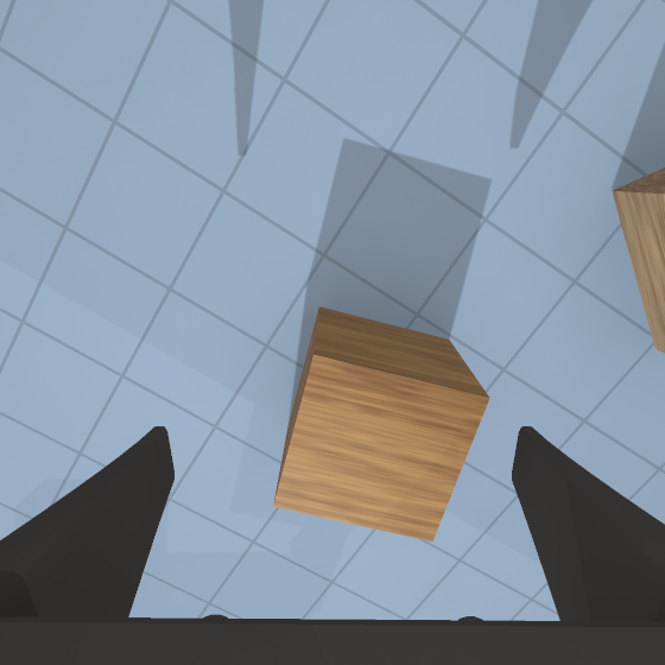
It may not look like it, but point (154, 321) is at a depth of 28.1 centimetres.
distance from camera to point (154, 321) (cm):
28.1
